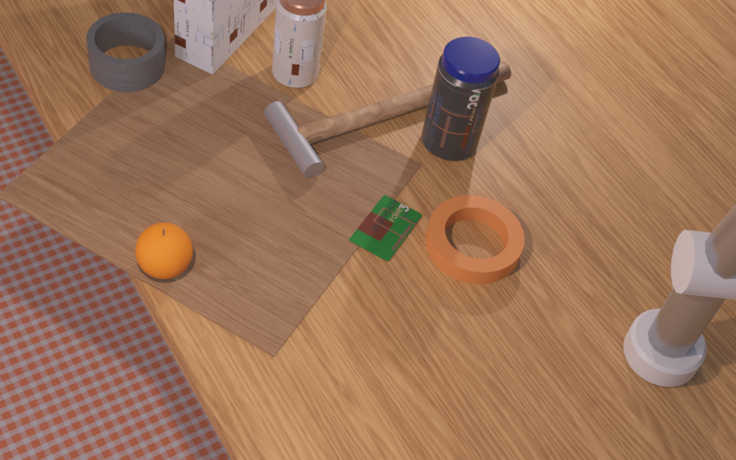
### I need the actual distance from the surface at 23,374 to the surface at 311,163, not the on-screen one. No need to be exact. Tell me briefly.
Looks like 0.79 m.

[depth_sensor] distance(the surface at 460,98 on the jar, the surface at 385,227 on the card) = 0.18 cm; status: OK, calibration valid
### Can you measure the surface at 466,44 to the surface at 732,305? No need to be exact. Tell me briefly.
Approximately 0.44 m.

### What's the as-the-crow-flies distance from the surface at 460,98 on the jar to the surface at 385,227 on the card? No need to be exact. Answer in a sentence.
About 0.18 m, going by the photo. Is 0.18 cm a typo?

